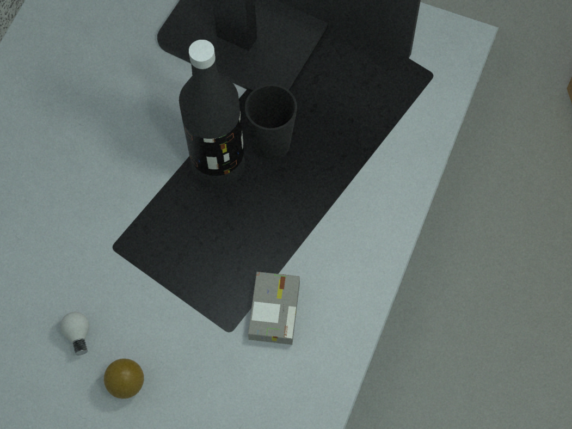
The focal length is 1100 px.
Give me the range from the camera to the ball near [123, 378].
Around 1.39 m.
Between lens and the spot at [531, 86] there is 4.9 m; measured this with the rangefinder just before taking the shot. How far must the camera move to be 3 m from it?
1.9 m.
